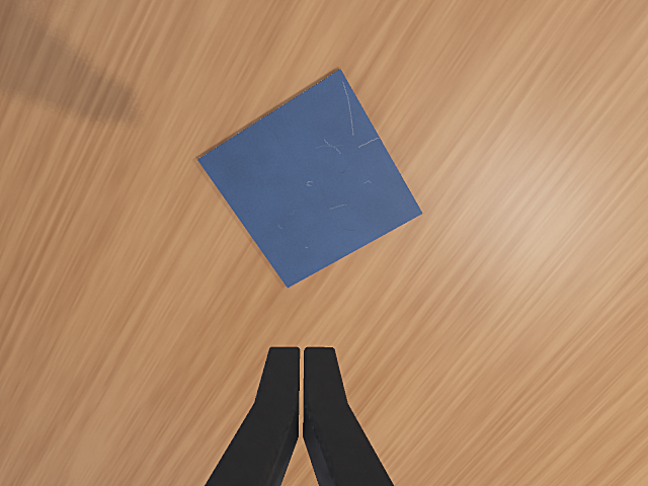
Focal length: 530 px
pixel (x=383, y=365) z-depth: 27.9 cm.
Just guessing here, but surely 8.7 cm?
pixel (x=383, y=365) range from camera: 27.9 cm.
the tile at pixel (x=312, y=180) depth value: 24.1 cm.
